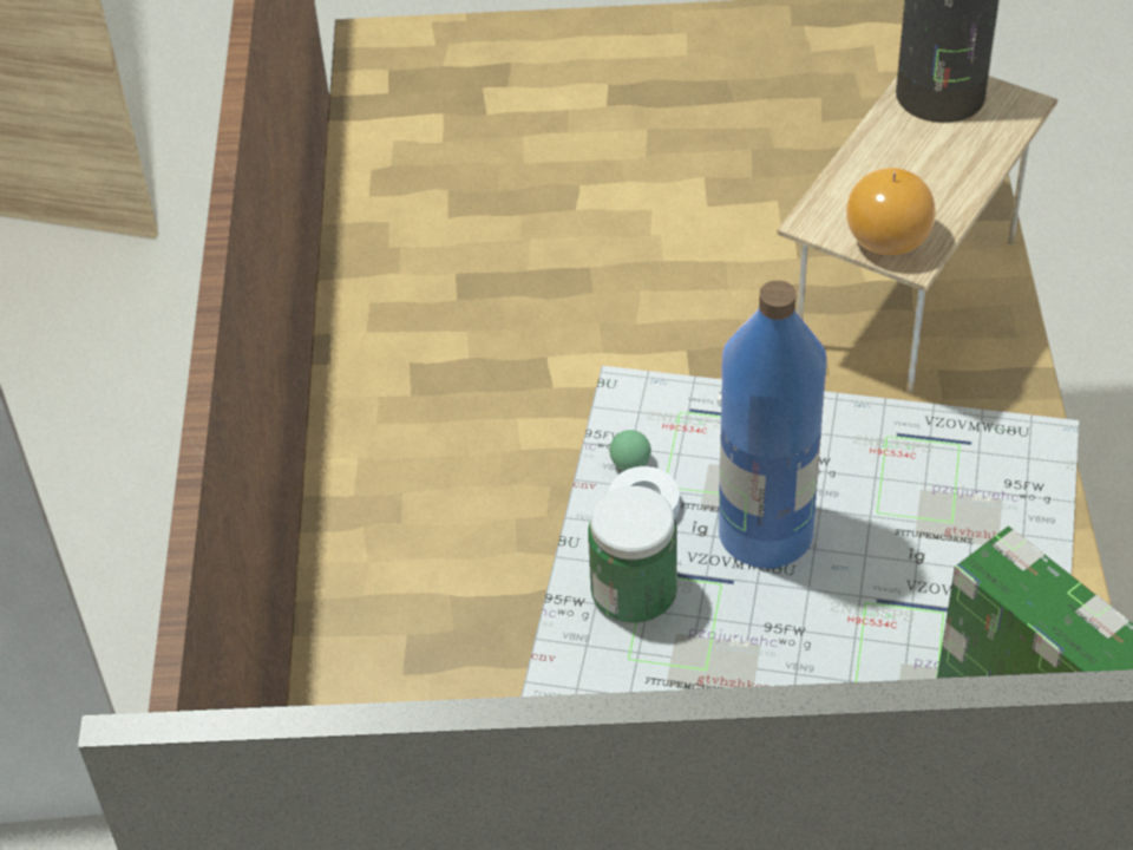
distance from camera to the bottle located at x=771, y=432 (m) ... 1.83
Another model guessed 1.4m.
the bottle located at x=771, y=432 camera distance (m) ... 1.83
